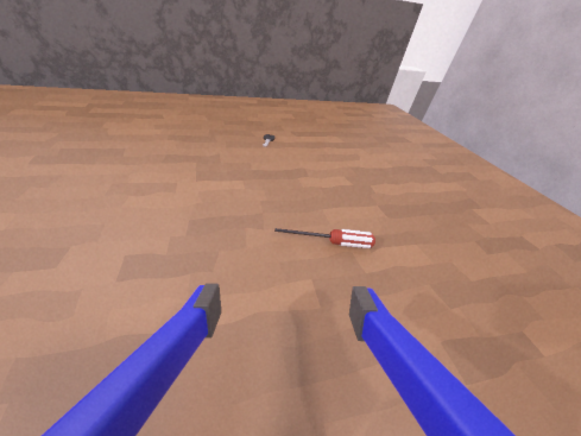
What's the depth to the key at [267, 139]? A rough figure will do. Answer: about 38 cm
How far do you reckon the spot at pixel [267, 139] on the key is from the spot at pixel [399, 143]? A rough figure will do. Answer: about 25 cm
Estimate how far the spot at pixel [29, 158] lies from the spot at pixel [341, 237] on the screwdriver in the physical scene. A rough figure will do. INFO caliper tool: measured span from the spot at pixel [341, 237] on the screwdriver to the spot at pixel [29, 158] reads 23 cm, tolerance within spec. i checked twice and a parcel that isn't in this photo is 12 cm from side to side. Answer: 23 cm
